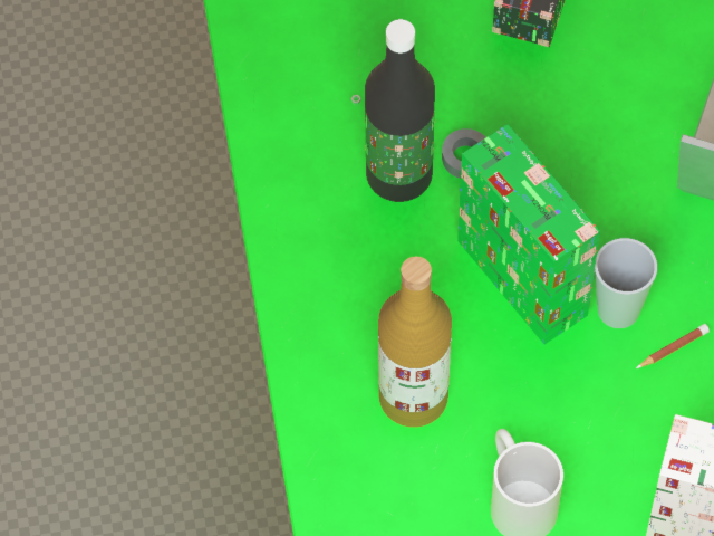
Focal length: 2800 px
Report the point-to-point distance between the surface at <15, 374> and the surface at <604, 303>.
About 128 centimetres.
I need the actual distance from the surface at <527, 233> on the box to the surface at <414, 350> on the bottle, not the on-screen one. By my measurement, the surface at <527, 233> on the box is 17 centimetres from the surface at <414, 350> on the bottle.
17 centimetres.
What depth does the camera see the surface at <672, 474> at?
About 268 centimetres.
